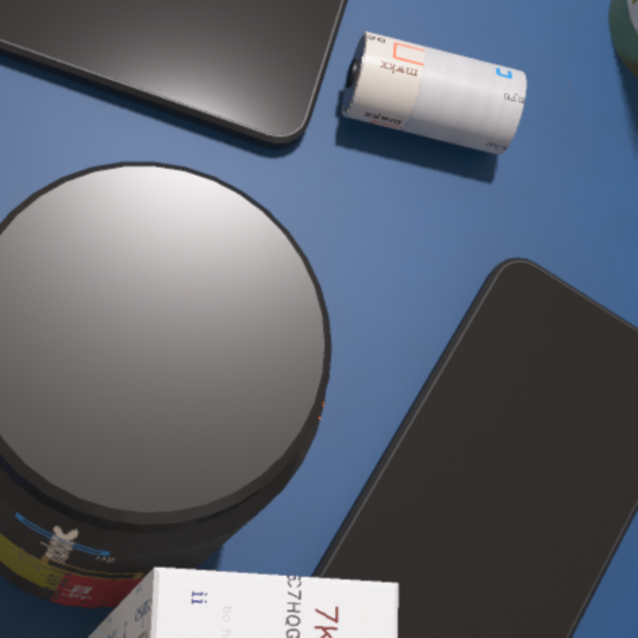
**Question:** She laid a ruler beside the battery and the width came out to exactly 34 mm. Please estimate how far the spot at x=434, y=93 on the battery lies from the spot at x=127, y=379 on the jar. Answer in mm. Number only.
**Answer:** 254

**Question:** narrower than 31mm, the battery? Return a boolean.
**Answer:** false

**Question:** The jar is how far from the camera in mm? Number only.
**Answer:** 399

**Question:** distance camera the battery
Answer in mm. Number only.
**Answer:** 603

